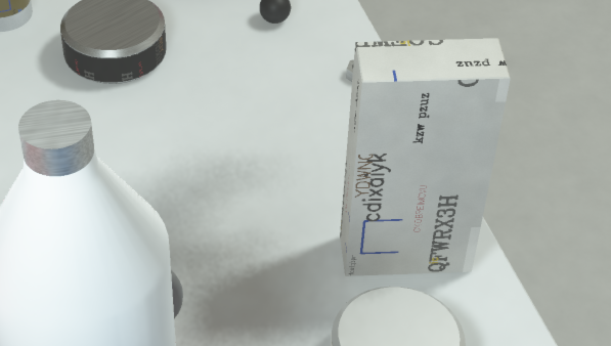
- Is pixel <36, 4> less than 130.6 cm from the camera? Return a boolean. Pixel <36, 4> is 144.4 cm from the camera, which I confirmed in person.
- false
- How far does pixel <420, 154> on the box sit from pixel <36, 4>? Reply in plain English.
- Straight line: 59.6 cm.
